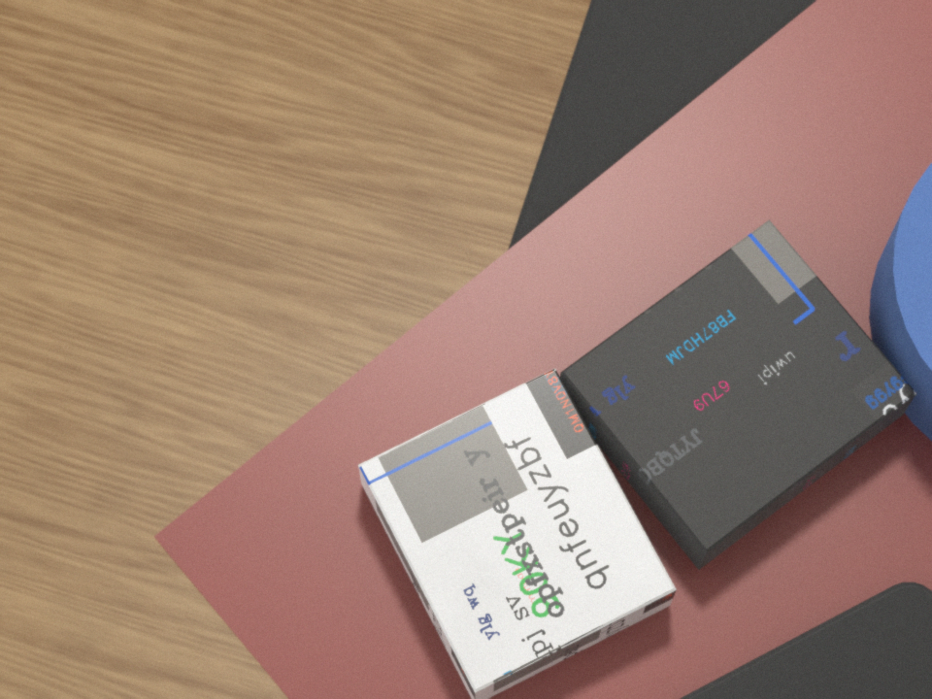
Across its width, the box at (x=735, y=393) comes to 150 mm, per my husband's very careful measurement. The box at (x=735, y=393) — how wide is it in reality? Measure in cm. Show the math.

Physical span: about 15.0 cm (as stated)
There's nothing to calculate: the width is 15.0 cm.
